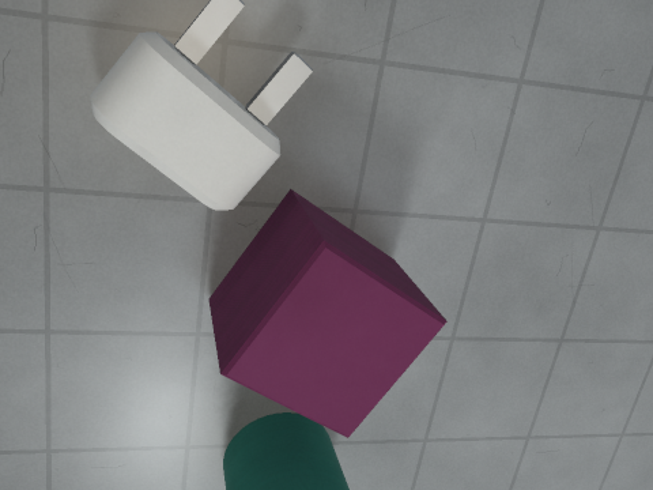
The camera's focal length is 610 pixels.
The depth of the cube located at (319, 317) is 5.6 in.
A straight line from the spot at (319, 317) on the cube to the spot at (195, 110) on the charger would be 2.2 in long.
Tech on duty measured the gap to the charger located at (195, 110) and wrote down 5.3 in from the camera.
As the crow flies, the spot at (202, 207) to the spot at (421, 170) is 2.5 in.
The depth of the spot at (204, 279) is 6.9 in.
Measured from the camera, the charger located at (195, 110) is 5.3 in away.
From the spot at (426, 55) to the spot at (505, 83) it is 1 in.
